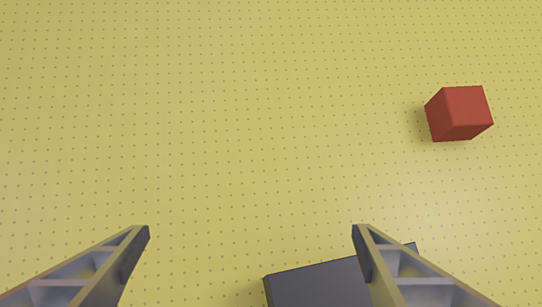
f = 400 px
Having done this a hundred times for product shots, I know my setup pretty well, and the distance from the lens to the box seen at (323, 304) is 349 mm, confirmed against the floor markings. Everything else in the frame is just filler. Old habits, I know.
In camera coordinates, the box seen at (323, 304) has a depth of 349 mm.
